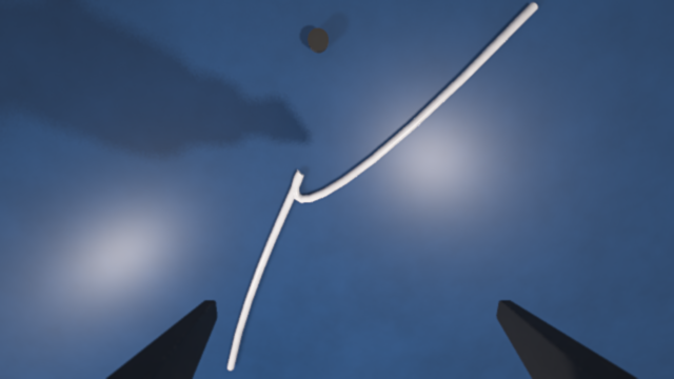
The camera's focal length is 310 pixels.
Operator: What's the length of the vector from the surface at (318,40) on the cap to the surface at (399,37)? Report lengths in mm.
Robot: Around 65 mm.
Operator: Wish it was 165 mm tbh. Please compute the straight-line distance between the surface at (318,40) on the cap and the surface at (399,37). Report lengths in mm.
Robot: Around 65 mm.
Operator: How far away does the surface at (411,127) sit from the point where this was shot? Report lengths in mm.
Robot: Around 260 mm.
